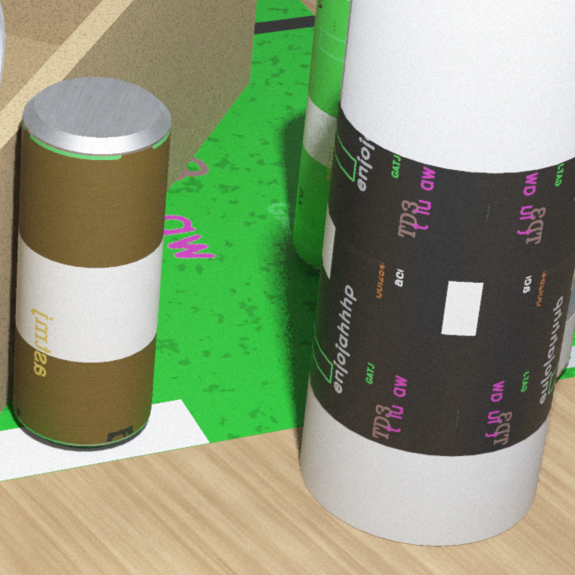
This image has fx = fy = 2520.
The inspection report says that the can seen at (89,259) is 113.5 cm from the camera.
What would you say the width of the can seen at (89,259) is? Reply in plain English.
6.6 cm wide.
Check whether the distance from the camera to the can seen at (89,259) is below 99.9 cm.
No.
